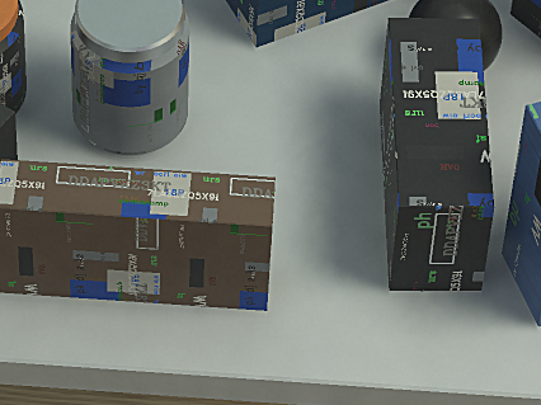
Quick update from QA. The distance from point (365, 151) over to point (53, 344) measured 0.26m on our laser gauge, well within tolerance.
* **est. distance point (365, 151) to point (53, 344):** 0.26m
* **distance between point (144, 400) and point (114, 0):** 1.04m
